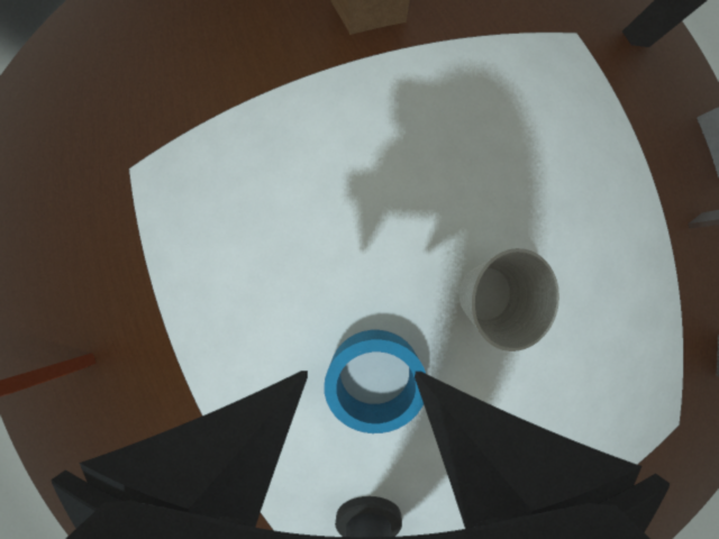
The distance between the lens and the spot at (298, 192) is 32.4 cm.
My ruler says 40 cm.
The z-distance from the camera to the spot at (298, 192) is 40 cm.
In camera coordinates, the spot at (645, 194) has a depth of 38.5 cm.
